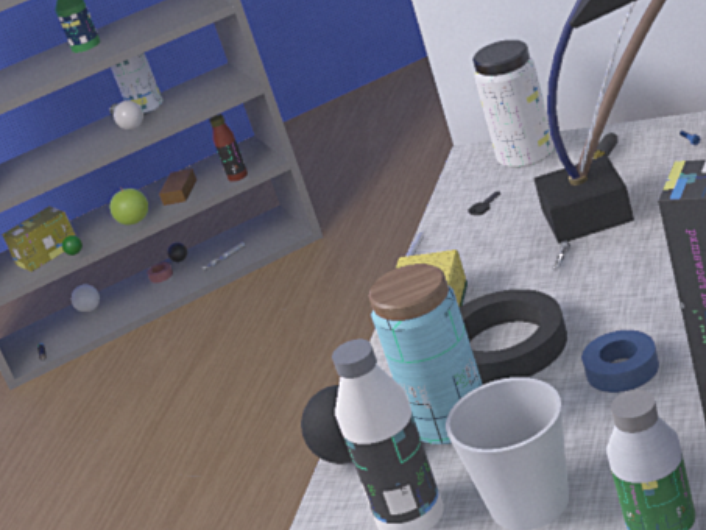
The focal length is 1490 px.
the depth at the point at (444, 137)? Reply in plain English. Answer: The z-distance from the camera to the point at (444, 137) is 3371 mm.
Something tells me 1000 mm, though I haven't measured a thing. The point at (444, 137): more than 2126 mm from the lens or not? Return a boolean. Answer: True
